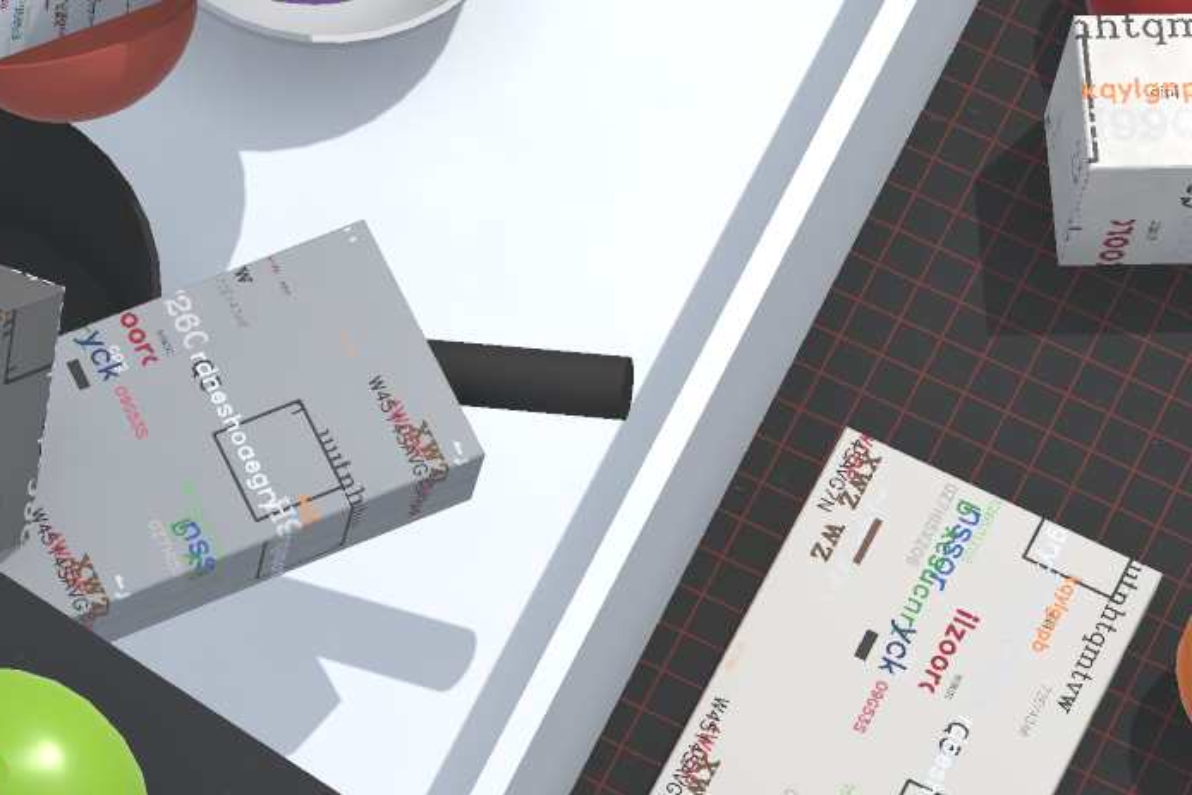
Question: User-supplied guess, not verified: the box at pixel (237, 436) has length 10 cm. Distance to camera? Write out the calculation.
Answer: Physical span: about 15.0 cm
Endpoints: (33, 509), (432, 351)
Span in pixels = sqrt((432 - 33)^2 + (509 - 351)^2) = 429 px
Focal length: about 5530 px
Depth = focal length * physical span / span in pixels = 5530 * 15.0 / 429 = 193.4 cm
